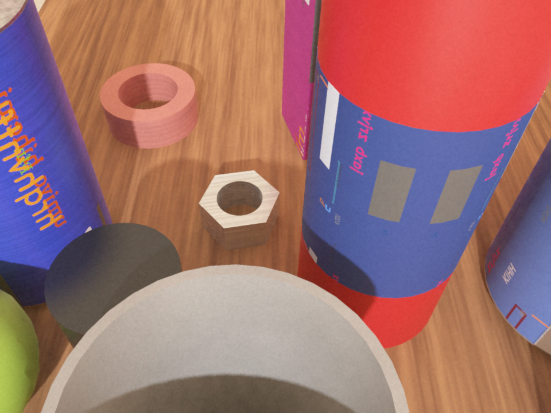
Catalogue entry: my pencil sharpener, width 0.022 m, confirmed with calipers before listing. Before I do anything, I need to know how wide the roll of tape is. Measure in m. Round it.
The roll of tape measures 0.05 m across.

